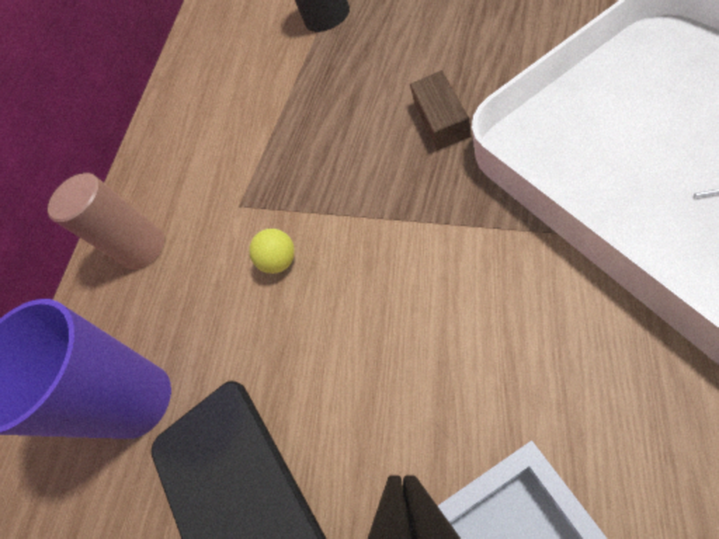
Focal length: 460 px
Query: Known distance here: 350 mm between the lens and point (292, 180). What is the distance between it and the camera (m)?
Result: 0.35 metres
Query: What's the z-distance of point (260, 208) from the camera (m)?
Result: approximately 0.347 metres
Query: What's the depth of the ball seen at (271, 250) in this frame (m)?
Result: approximately 0.291 metres
